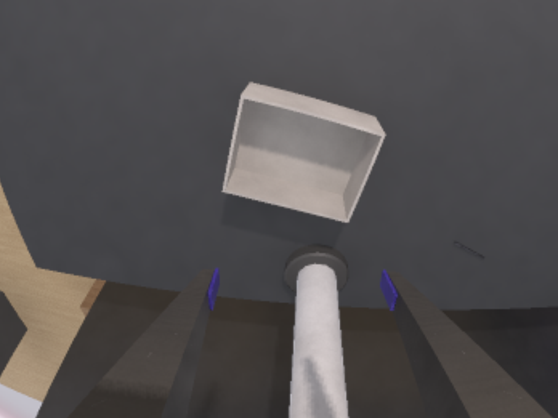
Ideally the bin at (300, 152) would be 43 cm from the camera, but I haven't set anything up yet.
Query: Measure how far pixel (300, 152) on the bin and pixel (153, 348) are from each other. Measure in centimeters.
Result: From pixel (300, 152) on the bin to pixel (153, 348) it is 32 cm.
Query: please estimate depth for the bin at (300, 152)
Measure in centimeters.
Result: Along the camera's viewing axis, the bin at (300, 152) is 38 cm out.
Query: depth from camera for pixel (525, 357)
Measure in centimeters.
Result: The distance between the lens and pixel (525, 357) is 66 cm.
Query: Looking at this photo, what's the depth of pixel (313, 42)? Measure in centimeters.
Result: The distance between the lens and pixel (313, 42) is 32 cm.
